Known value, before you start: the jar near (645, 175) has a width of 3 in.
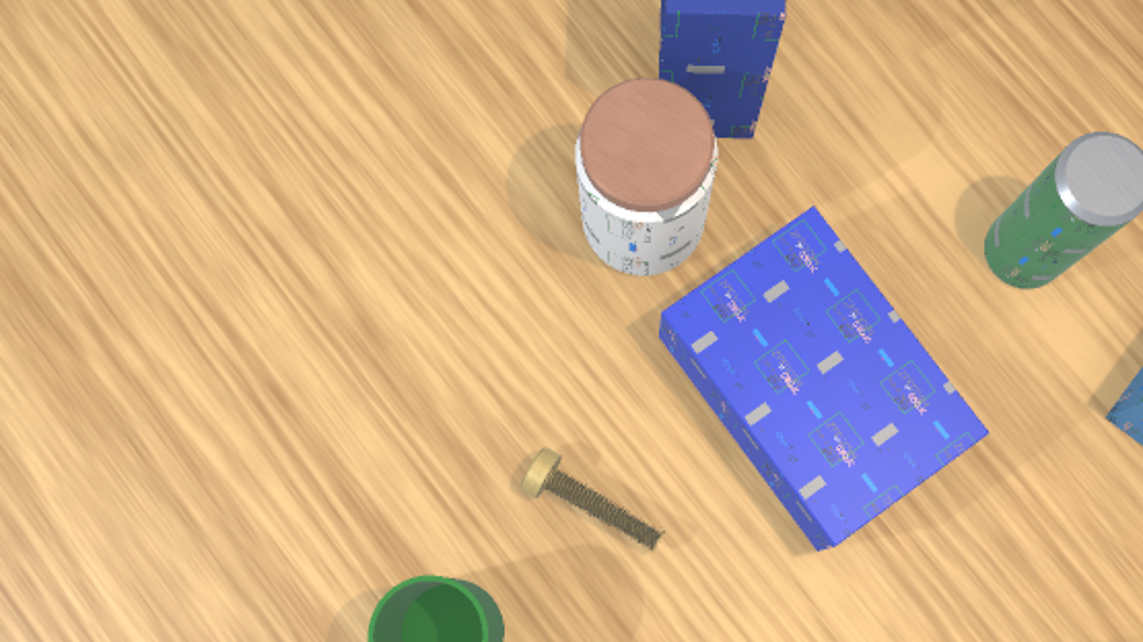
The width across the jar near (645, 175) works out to 3 in.
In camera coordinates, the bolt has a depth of 28 in.
